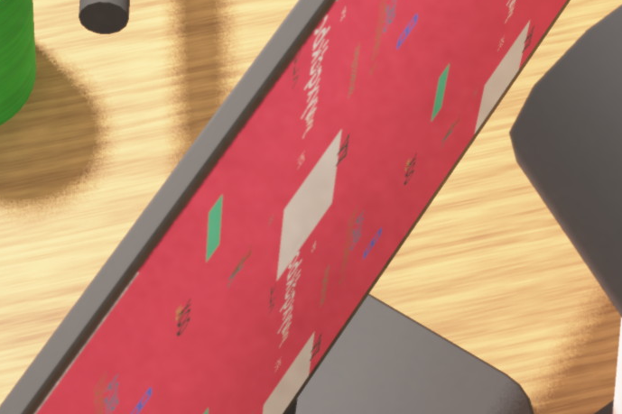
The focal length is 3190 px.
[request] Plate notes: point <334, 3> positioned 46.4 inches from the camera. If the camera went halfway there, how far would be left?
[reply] 23.2 inches
